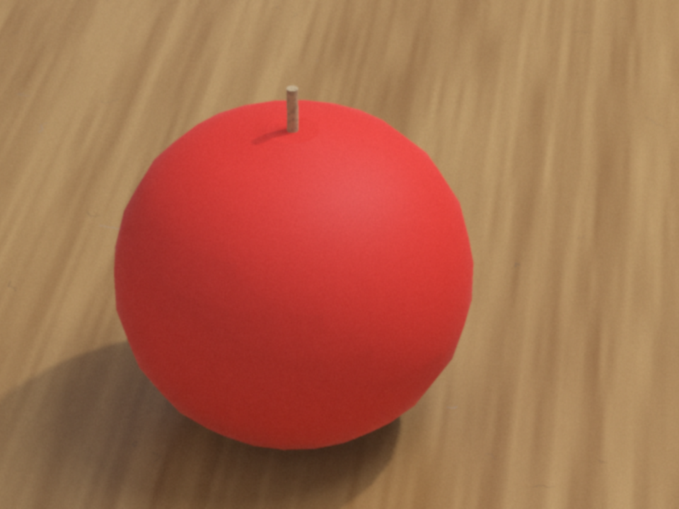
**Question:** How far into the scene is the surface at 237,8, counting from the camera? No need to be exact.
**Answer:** about 70 cm

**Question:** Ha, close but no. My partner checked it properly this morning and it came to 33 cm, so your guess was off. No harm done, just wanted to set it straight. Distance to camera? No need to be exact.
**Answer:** 33 cm

